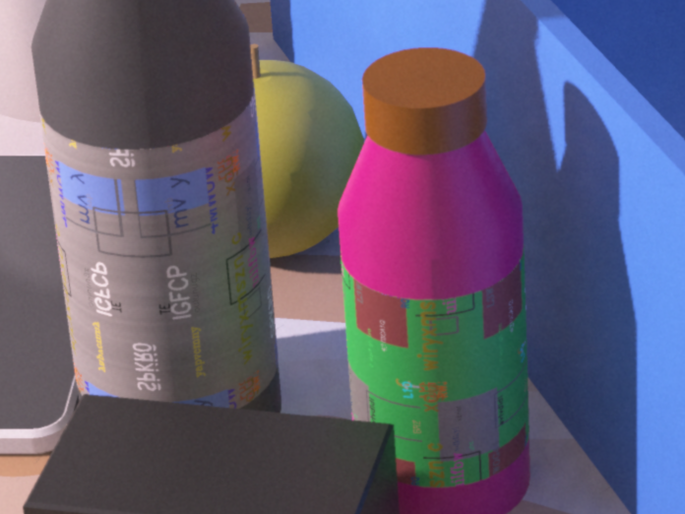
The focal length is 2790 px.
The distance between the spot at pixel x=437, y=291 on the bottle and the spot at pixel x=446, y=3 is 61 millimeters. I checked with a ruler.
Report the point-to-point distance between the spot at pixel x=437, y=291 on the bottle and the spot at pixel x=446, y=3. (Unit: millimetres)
61
